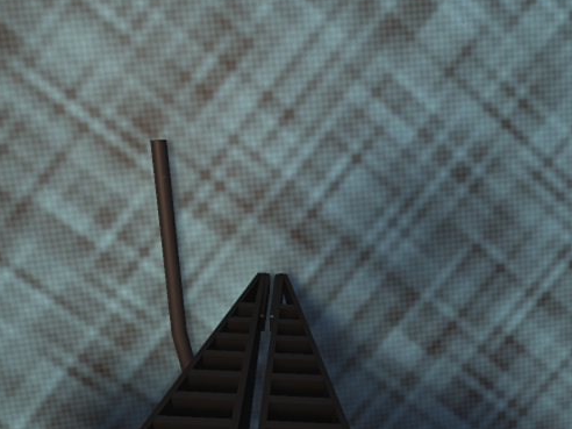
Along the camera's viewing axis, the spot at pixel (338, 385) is 15 cm out.
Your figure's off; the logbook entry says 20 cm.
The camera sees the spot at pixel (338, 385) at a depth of 20 cm.
